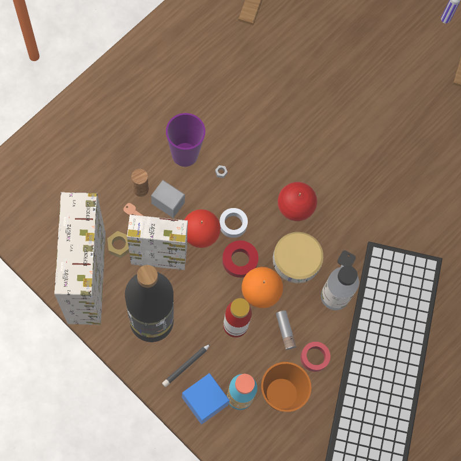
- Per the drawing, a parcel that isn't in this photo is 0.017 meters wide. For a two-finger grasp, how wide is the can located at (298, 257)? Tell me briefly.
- The physical width of the can located at (298, 257) comes out to 0.09 meters.
